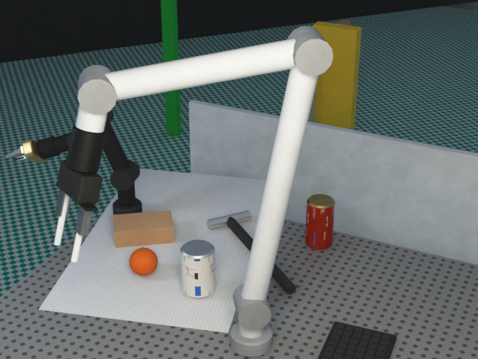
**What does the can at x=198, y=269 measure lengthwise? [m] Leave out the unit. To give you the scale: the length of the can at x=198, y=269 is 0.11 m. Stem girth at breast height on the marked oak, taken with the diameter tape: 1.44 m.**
0.11

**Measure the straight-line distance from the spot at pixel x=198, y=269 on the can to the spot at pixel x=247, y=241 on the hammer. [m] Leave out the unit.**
0.2

